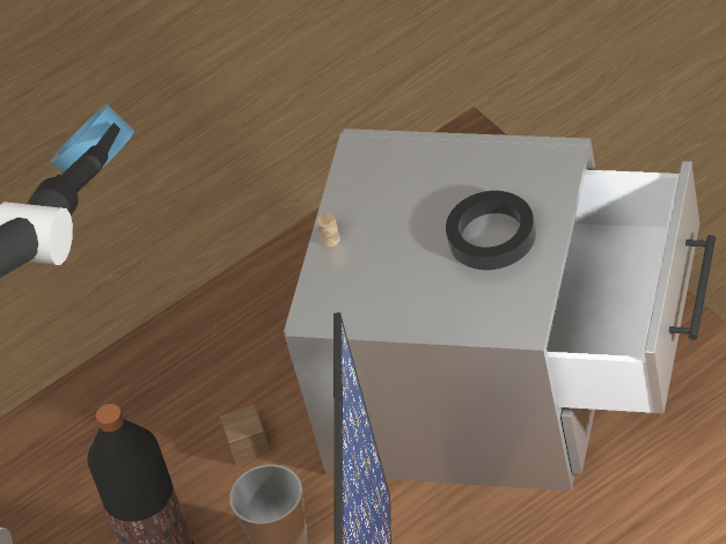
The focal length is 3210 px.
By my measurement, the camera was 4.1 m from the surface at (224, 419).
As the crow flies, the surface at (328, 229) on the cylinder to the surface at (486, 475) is 0.4 m.
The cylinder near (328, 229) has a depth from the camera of 3.9 m.
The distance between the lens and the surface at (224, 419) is 4.1 m.
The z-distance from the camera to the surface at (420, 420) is 3.9 m.
